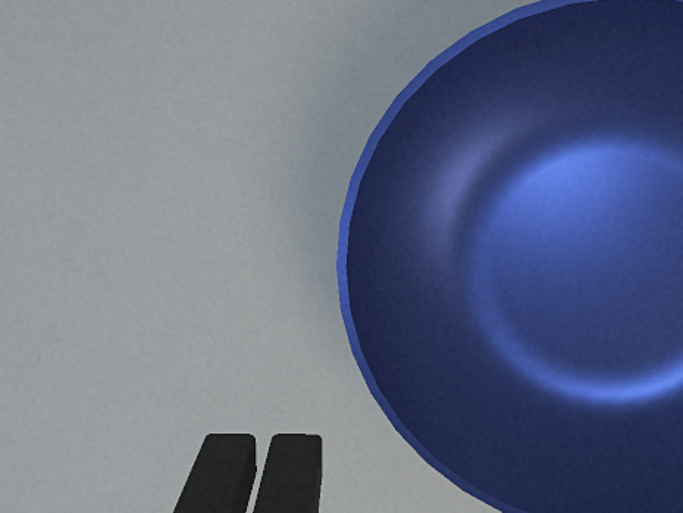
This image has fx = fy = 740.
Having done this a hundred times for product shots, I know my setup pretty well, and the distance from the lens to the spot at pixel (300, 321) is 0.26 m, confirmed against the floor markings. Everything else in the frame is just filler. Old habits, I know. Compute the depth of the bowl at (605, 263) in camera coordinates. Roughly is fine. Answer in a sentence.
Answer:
Relative to the camera, the bowl at (605, 263) sits at a depth of 0.23 m.
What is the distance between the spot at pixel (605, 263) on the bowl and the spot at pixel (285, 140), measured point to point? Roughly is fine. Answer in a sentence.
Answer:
The segment joining the spot at pixel (605, 263) on the bowl and the spot at pixel (285, 140) has a length of 0.11 m.
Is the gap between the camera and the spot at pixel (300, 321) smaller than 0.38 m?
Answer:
yep
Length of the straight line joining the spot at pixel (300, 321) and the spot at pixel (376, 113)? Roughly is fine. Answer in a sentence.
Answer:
The vector from the spot at pixel (300, 321) to the spot at pixel (376, 113) has a length of 0.08 m.
